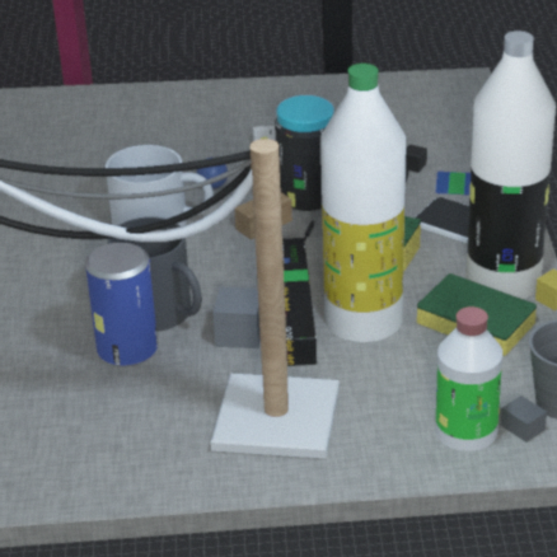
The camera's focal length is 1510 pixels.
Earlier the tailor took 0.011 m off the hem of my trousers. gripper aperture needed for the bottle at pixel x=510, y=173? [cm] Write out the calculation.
Depth ≈ 165.5 cm
Edge pixels: (472, 161), (549, 167)
Apparent span = √((549 - 472)² + (167 - 161)²) = 77 px
Real span = depth · apparent span / focal length = 165.5 · 77 / 1510 = 8.4 cm
